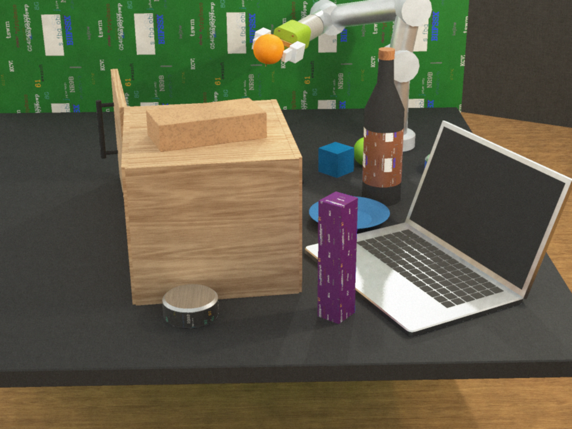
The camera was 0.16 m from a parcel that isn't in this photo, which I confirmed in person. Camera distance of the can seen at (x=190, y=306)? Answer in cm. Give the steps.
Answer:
Physical size ≈ 8.3 cm
Edge pixels: (162, 306), (218, 306)
Size in the image = 218 − 162 = 56 px
Focal length ≈ 940 px
Distance from the camera = focal length × physical size ÷ size in the image = 940 × 8.3 ÷ 56 = 139.3 cm
